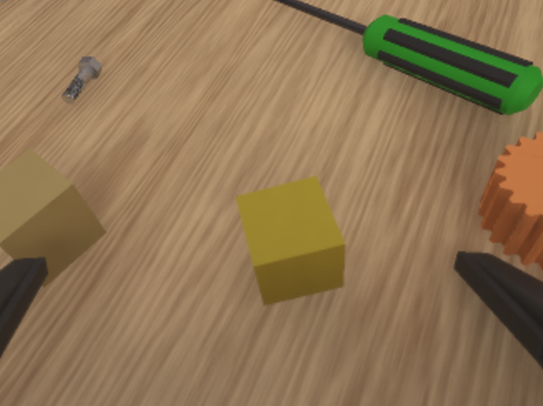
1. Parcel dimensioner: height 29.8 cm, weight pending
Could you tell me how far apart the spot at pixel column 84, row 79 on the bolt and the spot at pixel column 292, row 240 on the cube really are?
approximately 13.4 cm
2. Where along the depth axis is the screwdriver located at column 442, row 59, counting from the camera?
approximately 15.5 cm
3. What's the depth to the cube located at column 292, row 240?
approximately 10.9 cm
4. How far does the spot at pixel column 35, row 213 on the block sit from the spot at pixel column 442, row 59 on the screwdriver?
approximately 13.5 cm
